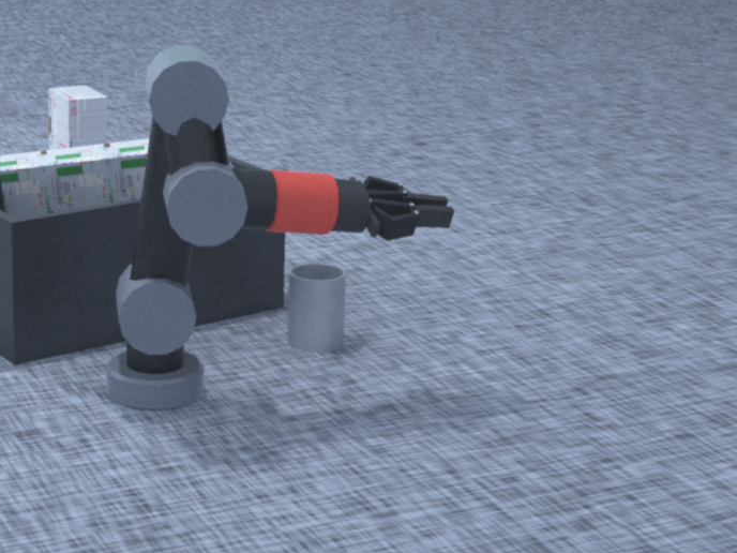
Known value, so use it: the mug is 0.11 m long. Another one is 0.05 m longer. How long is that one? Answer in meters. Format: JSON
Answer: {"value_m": 0.16}
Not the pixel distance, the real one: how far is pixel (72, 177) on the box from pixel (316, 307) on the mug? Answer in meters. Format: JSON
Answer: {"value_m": 0.34}
